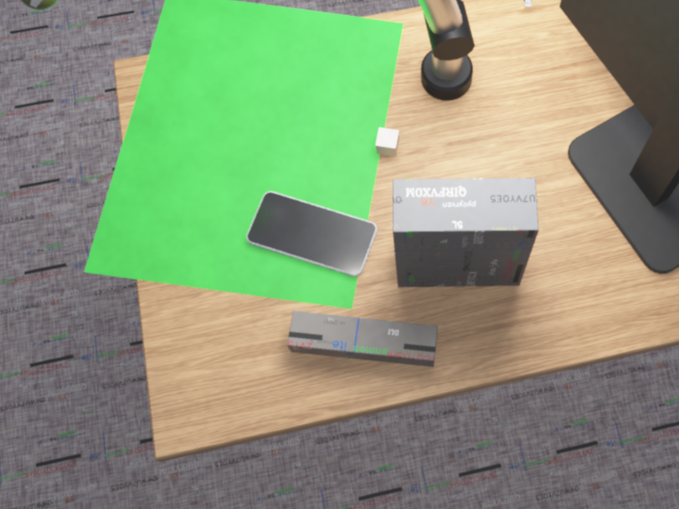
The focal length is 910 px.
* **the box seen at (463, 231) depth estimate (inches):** 38
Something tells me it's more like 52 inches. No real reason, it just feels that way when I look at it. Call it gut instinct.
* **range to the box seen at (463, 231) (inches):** 38
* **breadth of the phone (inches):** 3
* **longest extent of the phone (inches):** 6
